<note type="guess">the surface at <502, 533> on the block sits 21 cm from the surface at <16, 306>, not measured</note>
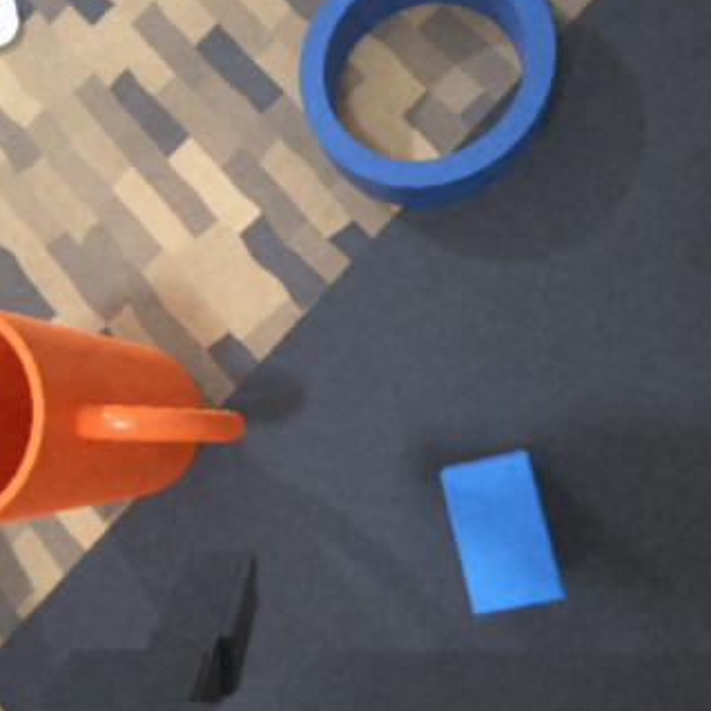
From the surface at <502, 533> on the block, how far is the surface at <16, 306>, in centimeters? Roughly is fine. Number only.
24

